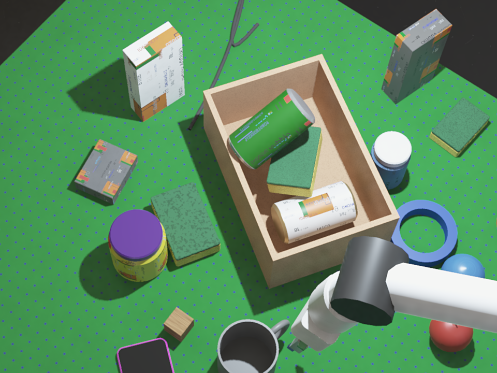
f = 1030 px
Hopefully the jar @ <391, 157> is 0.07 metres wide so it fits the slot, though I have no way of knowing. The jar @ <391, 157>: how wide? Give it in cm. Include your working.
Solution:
Depth ≈ 159.0 cm
Opposite edges: (376, 166), (411, 149)
Size in pixels = √((411 − 376)² + (166 − 149)²) = 39 px
Real size = depth × size in pixels / focal length = 159.0 × 39 / 1030 = 6.0 cm
